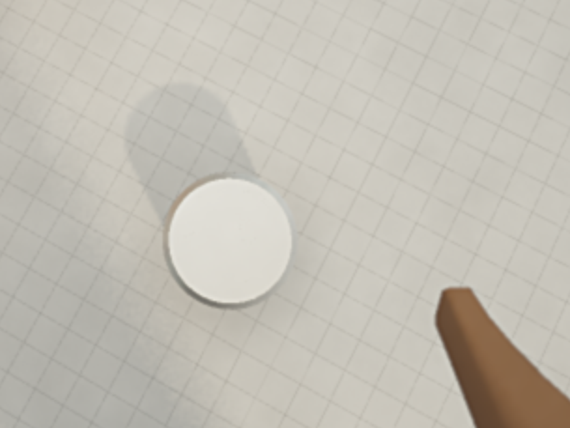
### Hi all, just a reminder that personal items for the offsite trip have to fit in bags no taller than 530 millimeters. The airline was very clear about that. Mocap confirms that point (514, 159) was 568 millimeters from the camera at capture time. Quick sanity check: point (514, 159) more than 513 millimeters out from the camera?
Yes

